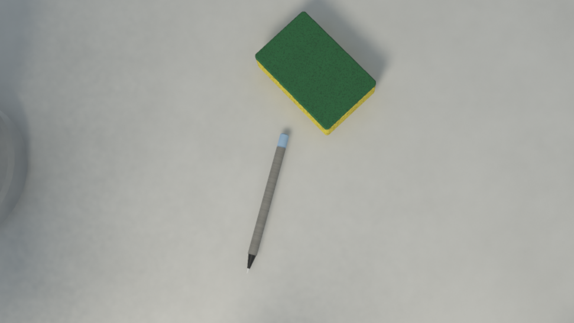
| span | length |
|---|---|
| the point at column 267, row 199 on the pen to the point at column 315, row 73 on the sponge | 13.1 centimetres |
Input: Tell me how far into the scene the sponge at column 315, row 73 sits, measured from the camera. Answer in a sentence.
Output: The camera is separated from the sponge at column 315, row 73 by 69.4 centimetres.
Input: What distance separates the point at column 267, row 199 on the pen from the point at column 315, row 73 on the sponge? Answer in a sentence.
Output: In the real scene, the point at column 267, row 199 on the pen and the point at column 315, row 73 on the sponge are separated by 13.1 centimetres, point to point.
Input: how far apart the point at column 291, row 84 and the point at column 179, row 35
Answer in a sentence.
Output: The straight-line distance between the point at column 291, row 84 and the point at column 179, row 35 is 13.8 centimetres.
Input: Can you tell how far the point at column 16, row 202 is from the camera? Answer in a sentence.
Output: The point at column 16, row 202 has a depth from the camera of 71.7 centimetres.
